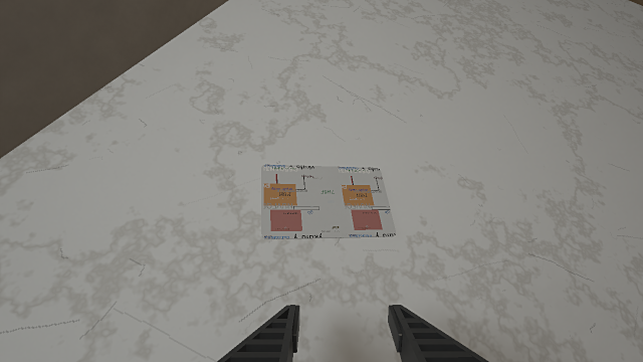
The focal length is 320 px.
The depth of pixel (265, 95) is 254mm.
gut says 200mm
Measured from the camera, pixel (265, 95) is 254mm away.
